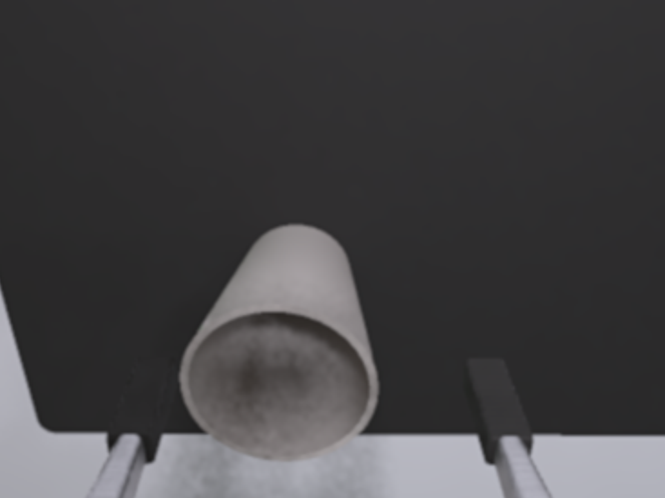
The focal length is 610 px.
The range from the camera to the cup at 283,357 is 30.2 centimeters.
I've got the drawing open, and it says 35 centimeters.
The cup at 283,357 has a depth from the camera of 35 centimeters.
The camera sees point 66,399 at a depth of 42.3 centimeters.
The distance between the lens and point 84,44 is 30.5 centimeters.
